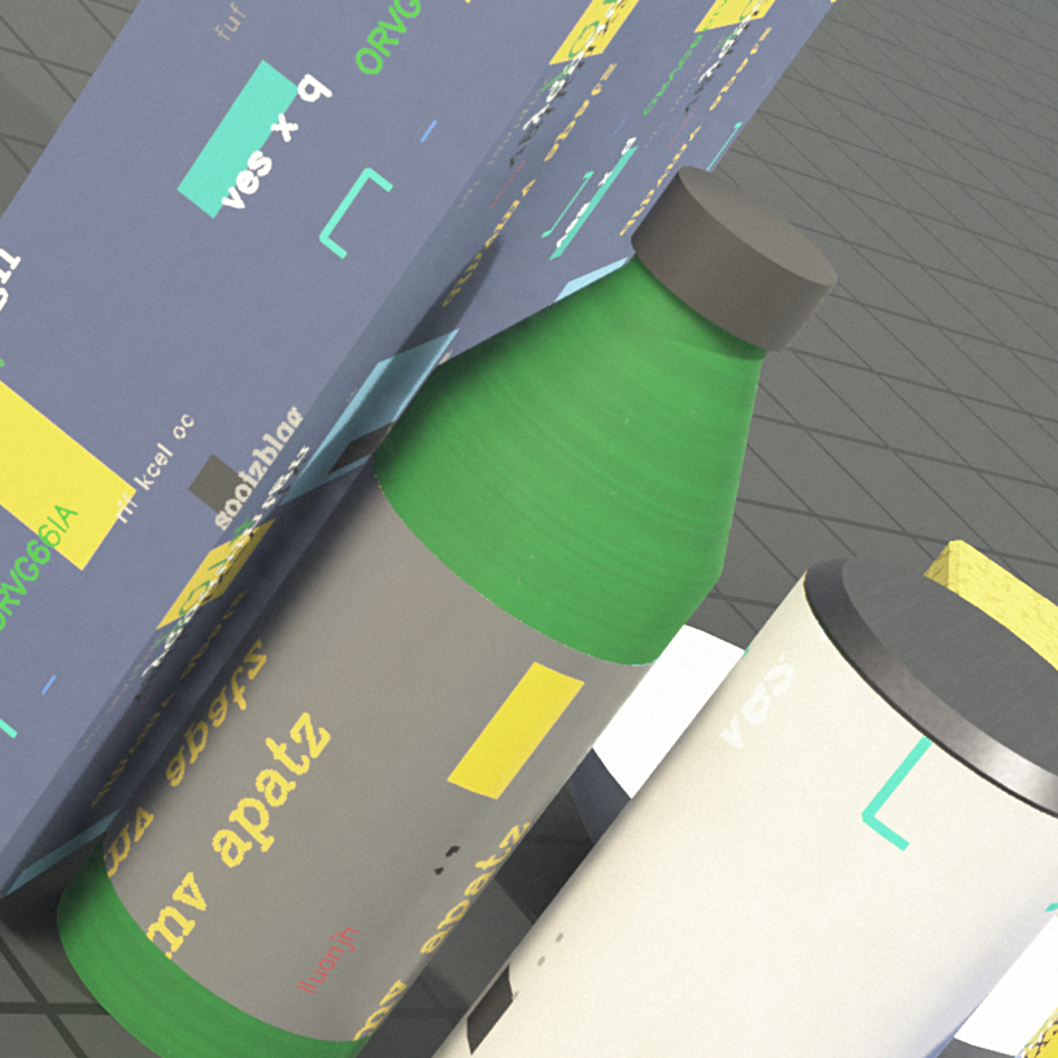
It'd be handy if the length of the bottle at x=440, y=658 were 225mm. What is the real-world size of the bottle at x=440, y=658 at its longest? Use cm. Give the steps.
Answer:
Depth ≈ 58.8 cm
Opposite edges: (146, 1046), (773, 211)
Apparent span = sqrt((773 - 146)^2 + (1046 - 211)^2) = 1044 px
Focal length ≈ 3690 px
Real span = depth * apparent span / focal length = 58.8 * 1044 / 3690 = 16.6 cm
